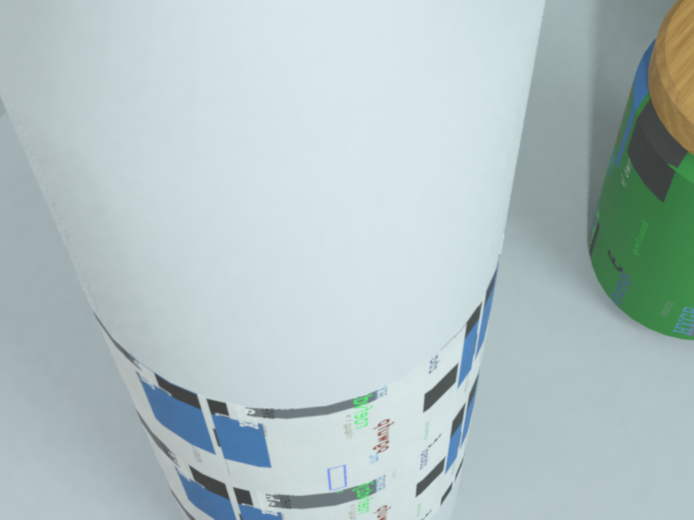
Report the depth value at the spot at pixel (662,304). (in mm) 395
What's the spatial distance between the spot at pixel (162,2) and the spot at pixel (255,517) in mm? 172
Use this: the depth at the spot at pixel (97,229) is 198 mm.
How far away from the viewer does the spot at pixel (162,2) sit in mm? 159
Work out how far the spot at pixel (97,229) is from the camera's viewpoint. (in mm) 198
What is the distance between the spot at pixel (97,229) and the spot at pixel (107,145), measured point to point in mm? 27
